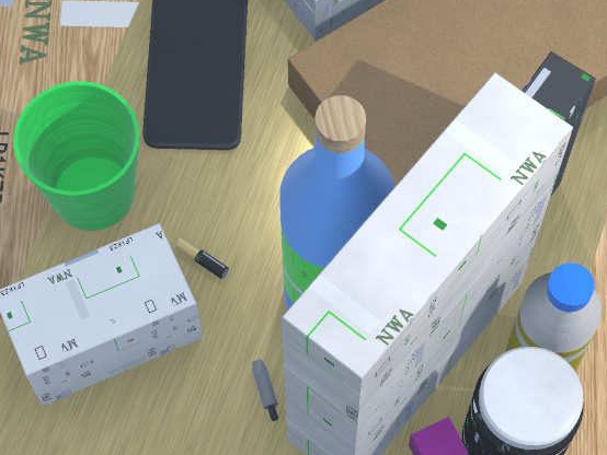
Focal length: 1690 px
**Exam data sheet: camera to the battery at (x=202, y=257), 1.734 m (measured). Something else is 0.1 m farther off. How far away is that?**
1.834 m

